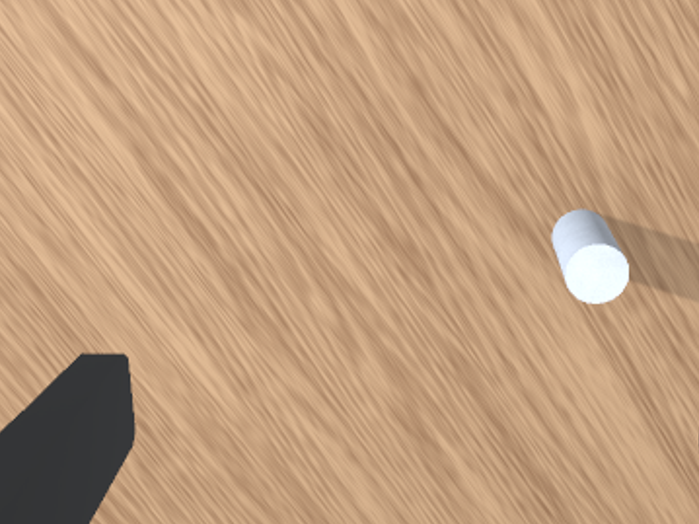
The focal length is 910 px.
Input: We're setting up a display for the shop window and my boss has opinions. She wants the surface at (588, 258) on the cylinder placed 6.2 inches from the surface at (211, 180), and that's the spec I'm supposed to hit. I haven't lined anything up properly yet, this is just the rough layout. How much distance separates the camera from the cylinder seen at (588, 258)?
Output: ~15 inches
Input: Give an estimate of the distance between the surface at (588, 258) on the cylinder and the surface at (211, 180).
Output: ~7.2 inches
